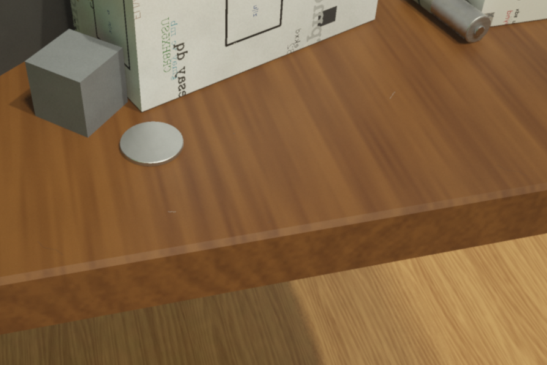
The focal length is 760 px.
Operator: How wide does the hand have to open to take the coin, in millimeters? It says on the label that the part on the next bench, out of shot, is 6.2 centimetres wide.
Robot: 25
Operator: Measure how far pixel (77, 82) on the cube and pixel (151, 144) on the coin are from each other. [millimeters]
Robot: 38
